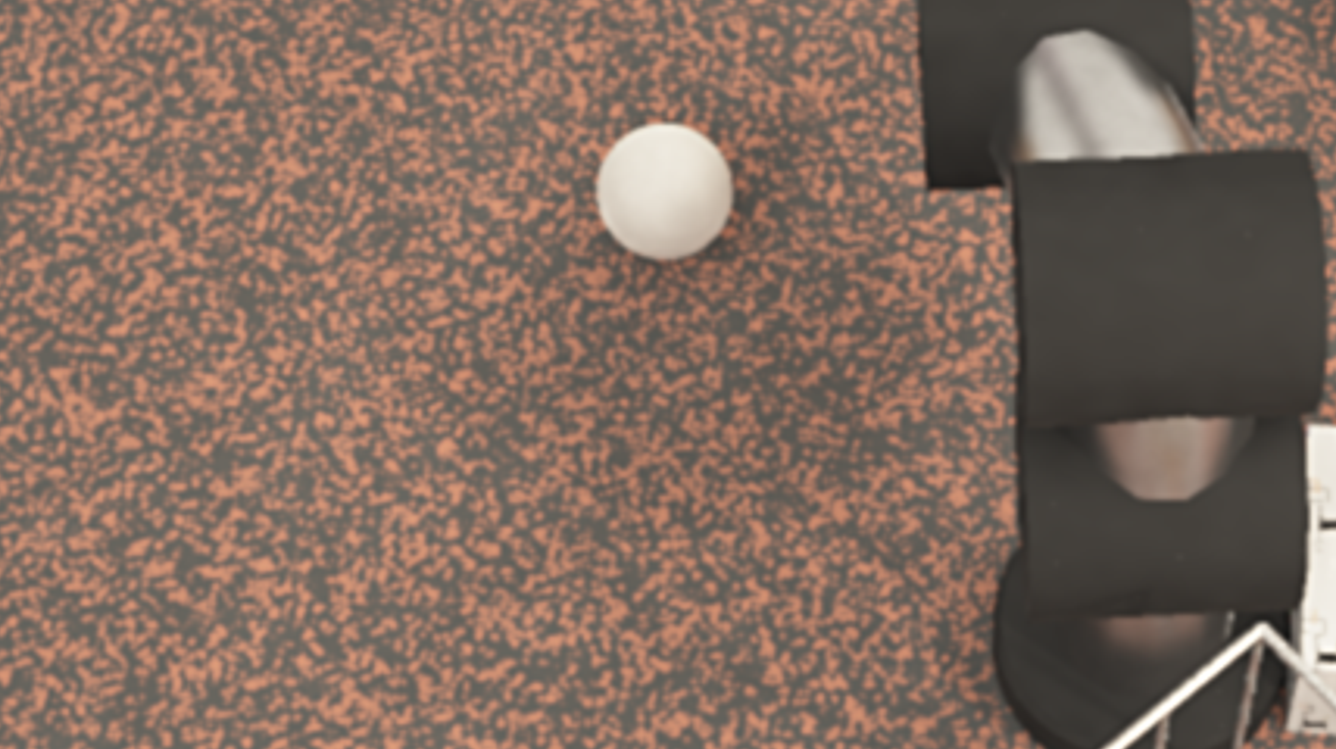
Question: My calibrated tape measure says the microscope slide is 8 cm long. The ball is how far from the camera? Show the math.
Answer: Actual size ≈ 6.7 cm
Opposite edges: (617, 144), (712, 239)
Size in the image = sqrt((712 - 617)^2 + (239 - 144)^2) = 134 px
Focal length ≈ 2750 px
Distance from the camera = focal length * actual size / size in the image = 2750 * 6.7 / 134 = 137.5 cm
